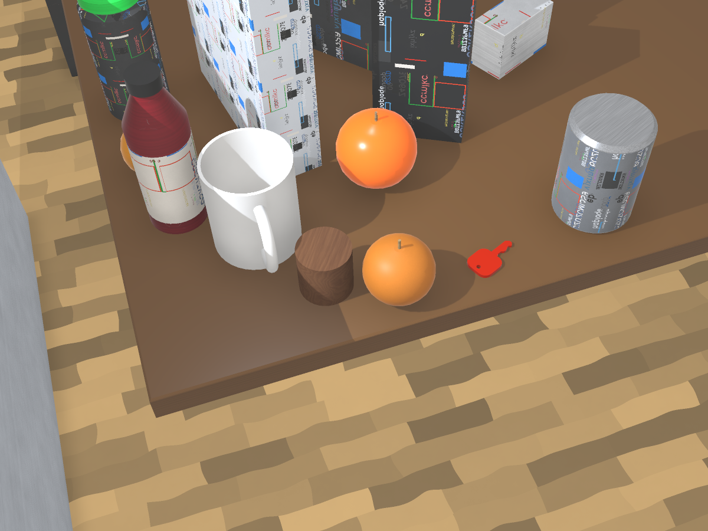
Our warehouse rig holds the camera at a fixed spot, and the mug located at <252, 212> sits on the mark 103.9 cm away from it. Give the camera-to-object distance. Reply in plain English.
That's 103.9 cm.
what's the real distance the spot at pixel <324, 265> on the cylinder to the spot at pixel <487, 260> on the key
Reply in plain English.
It comes to 21.7 cm.
